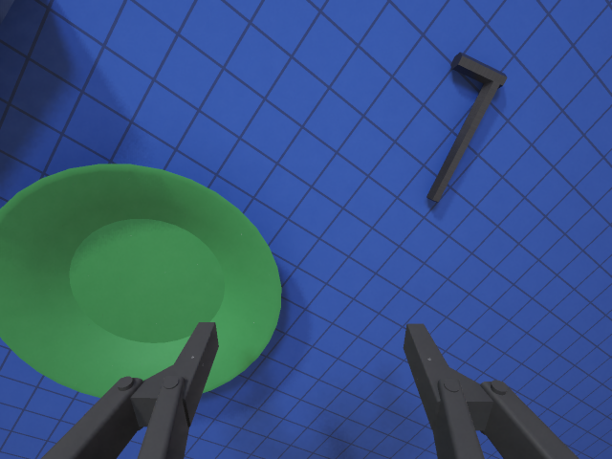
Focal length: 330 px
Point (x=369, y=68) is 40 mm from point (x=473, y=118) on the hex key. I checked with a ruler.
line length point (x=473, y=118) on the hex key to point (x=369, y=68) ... 40 mm
